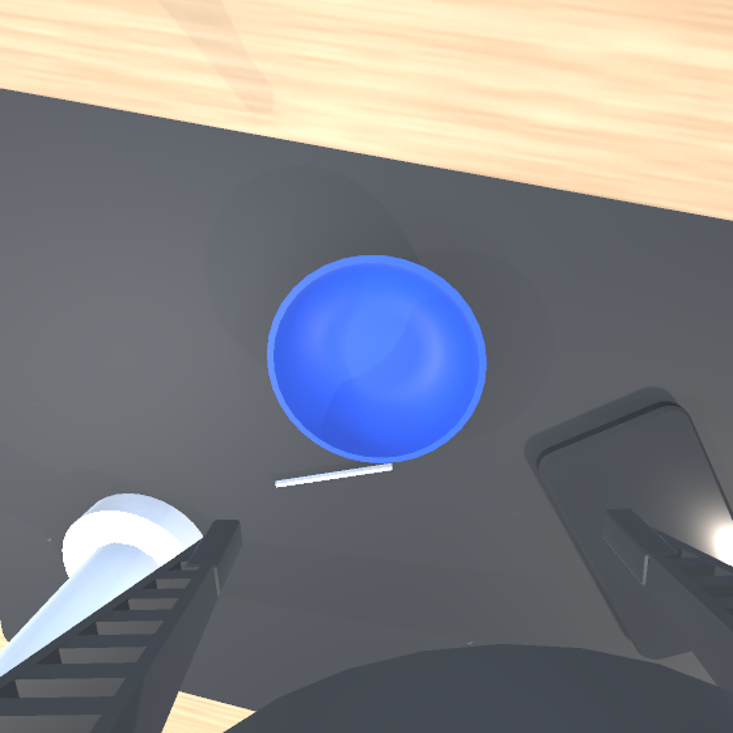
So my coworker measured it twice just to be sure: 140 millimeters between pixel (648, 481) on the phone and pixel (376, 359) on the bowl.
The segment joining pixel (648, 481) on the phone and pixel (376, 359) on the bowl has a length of 140 millimeters.
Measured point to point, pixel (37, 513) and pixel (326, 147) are 279 millimeters apart.
